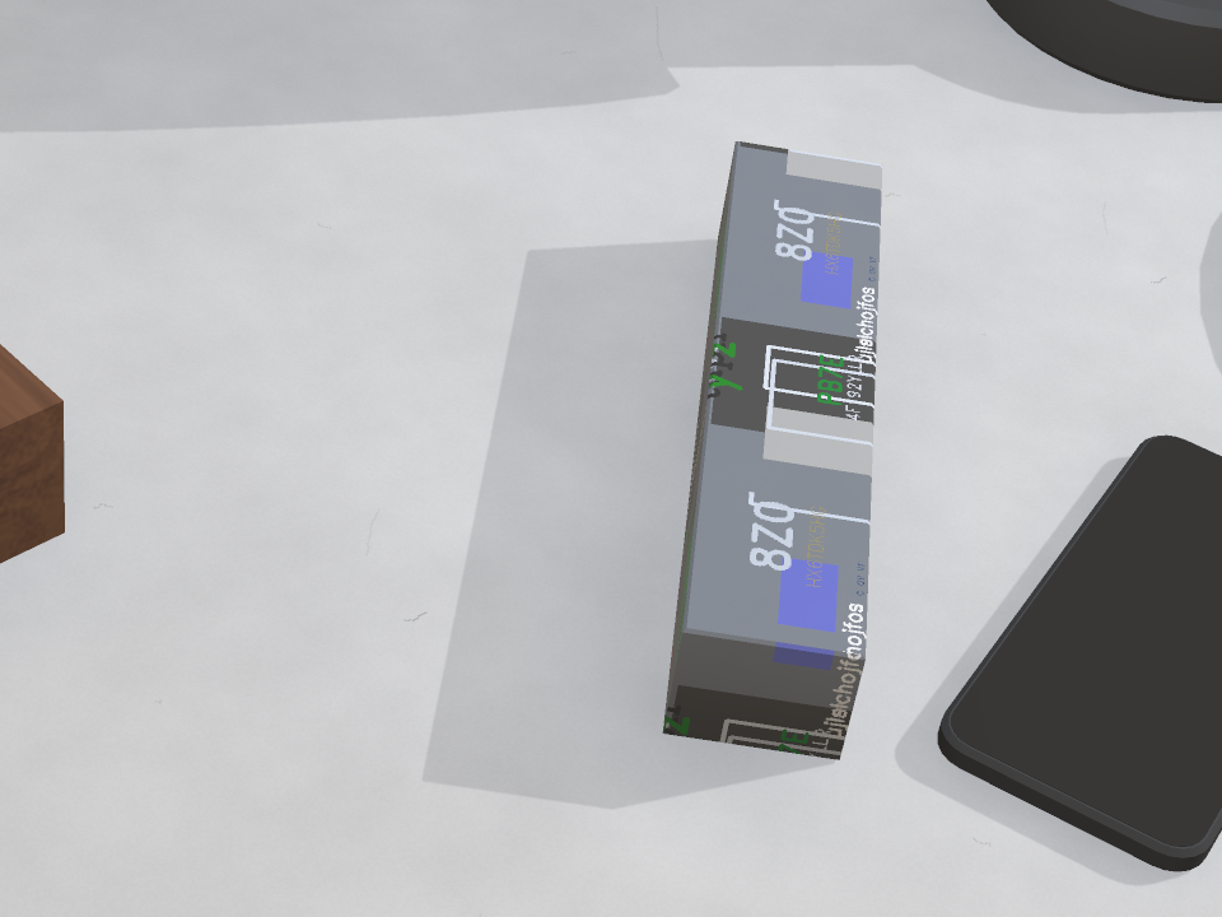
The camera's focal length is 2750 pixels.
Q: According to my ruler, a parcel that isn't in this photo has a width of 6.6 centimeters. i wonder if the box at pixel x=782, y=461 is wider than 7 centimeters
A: No
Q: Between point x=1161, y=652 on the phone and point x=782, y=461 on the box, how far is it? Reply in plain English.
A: Around 10.8 centimeters.
